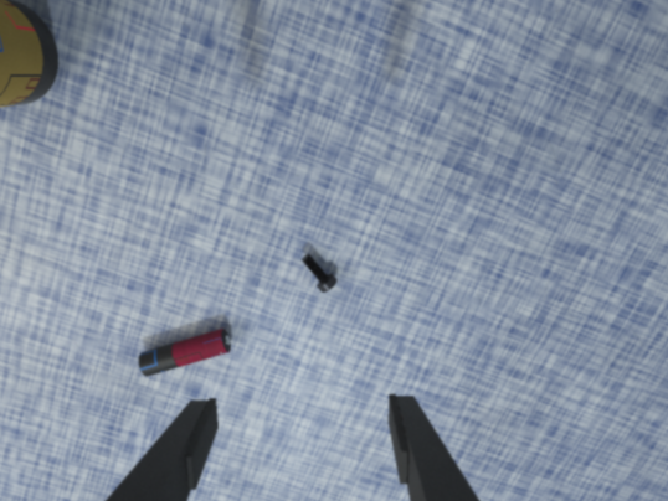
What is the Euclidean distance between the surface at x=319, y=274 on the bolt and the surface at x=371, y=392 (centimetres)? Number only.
8.6

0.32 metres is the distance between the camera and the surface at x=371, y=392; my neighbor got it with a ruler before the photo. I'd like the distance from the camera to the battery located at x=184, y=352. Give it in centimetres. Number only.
29.4

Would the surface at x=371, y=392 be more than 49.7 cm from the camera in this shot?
no

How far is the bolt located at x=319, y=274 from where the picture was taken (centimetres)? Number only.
28.6

